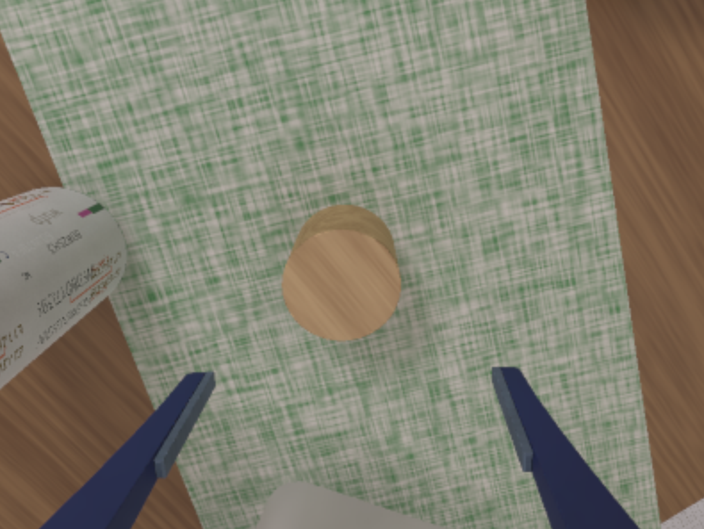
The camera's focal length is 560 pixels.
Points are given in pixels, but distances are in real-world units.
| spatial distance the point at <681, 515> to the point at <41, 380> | 148.4 cm. |
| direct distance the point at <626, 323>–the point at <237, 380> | 18.2 cm. |
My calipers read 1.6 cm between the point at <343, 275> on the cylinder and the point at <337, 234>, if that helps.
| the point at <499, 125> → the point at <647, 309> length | 11.5 cm. |
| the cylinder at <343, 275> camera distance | 21 cm. |
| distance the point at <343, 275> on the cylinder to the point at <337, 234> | 1.6 cm. |
